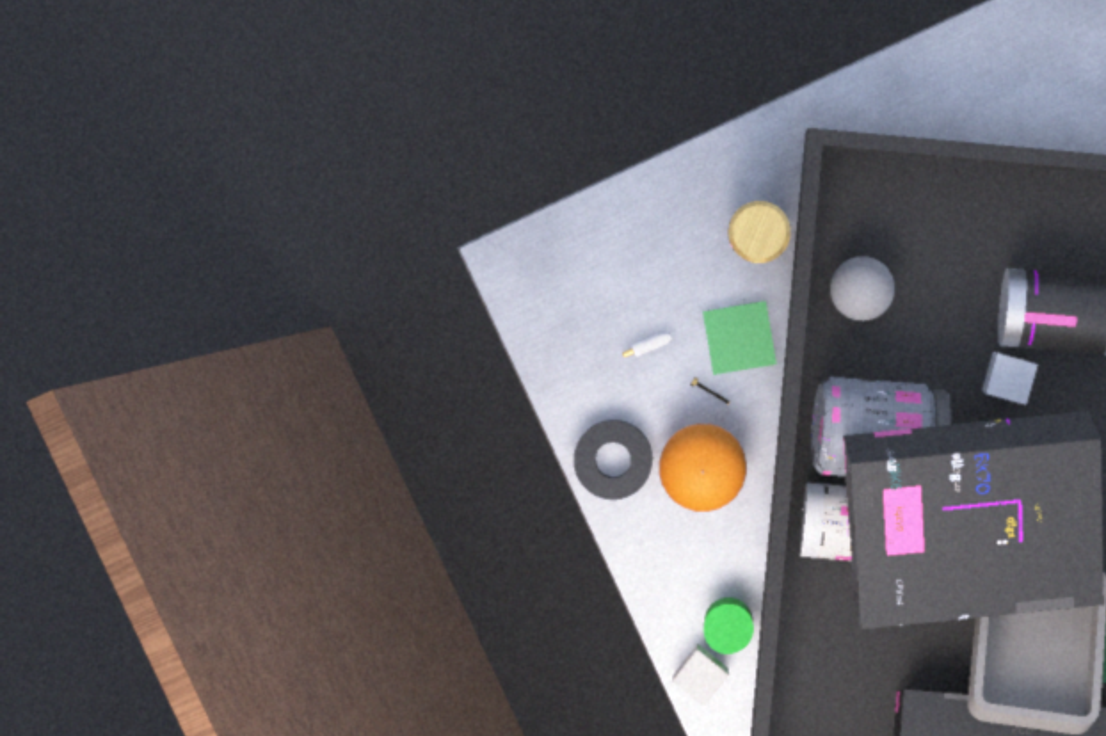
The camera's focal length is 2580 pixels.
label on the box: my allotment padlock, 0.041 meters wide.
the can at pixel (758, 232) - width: 0.05 meters
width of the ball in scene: 0.05 meters
